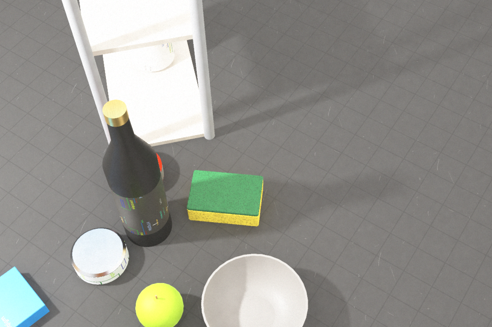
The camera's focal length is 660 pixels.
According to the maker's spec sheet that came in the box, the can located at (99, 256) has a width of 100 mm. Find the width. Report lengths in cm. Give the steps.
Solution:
Real span ≈ 10.0 cm (your figure)
So the width is 10.0 cm.
